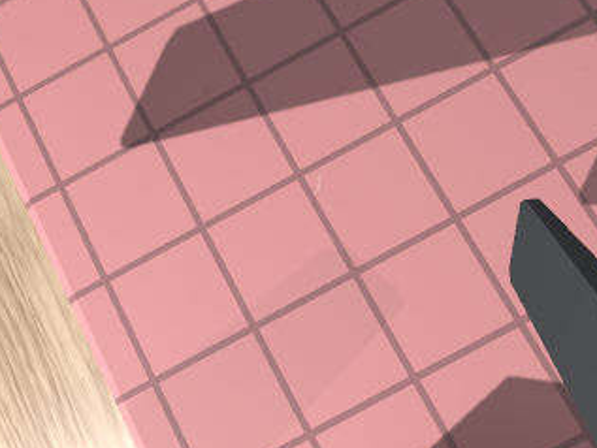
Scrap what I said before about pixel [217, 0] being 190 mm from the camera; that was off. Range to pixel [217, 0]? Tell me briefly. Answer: Estimated at 165 mm.
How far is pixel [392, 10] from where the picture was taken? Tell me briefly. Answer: I'd estimate 164 mm.
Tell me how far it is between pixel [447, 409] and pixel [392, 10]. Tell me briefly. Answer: Estimated: 77 mm.
